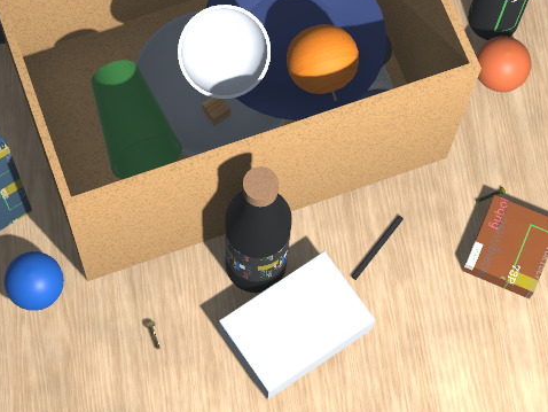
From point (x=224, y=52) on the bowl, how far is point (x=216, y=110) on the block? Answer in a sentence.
From point (x=224, y=52) on the bowl to point (x=216, y=110) on the block it is 0.12 m.
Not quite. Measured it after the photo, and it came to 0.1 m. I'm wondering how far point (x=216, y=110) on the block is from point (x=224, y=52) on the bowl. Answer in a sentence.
Measured point to point, point (x=224, y=52) on the bowl and point (x=216, y=110) on the block are 0.1 m apart.
